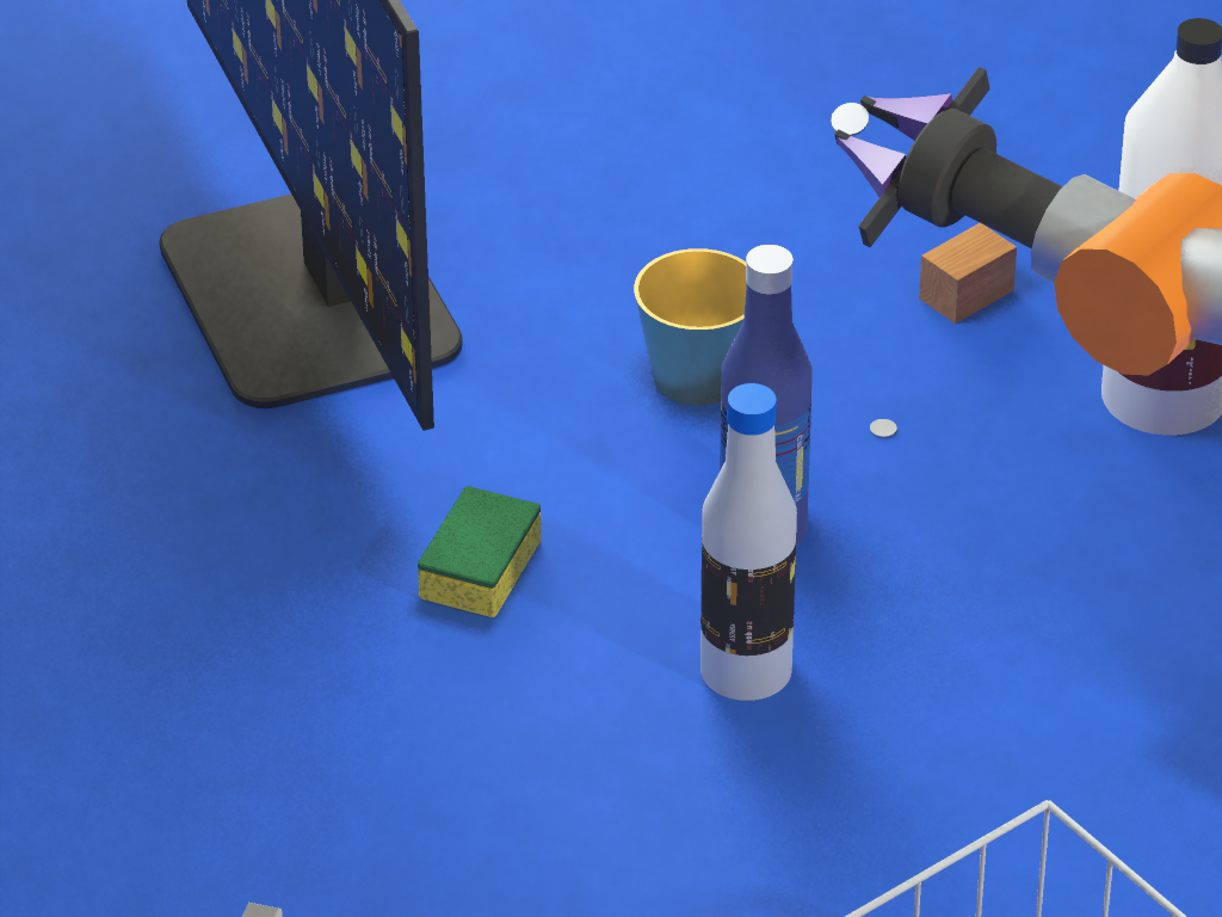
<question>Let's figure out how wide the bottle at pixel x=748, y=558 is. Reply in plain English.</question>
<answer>6 centimetres wide.</answer>
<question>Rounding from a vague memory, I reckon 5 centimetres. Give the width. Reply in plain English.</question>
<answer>Maybe 6 centimetres.</answer>
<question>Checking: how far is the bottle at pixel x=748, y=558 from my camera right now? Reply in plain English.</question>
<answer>Depth: 284 centimetres.</answer>
